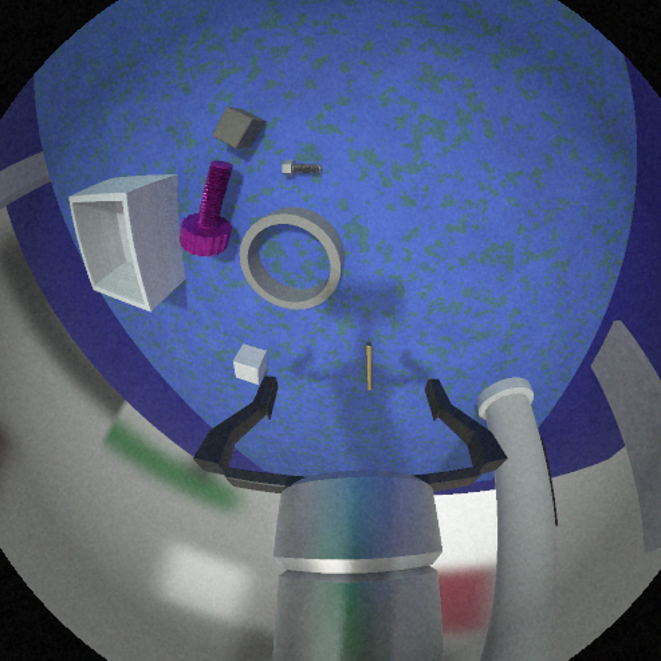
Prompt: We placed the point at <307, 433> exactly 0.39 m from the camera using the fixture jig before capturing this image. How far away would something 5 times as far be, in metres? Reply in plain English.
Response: That comes to 1.95 m.

